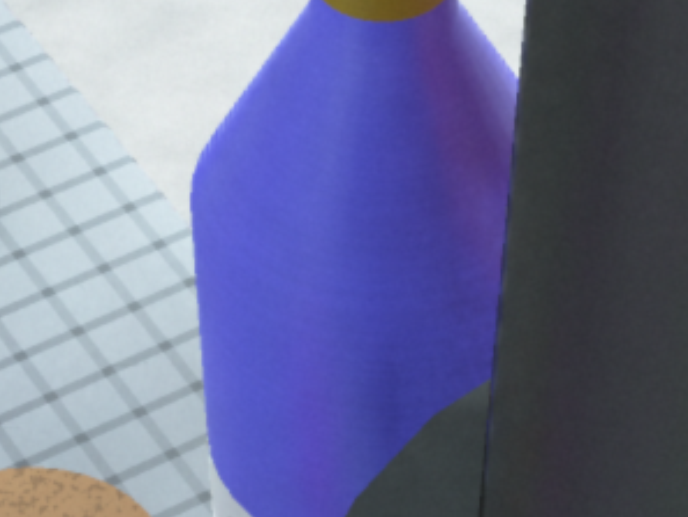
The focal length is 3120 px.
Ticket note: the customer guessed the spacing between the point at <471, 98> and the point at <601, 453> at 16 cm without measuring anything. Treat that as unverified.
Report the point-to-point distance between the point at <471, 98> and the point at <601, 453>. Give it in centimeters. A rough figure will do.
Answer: Approximately 14 cm.
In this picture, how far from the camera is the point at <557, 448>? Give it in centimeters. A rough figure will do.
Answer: Approximately 55 cm.
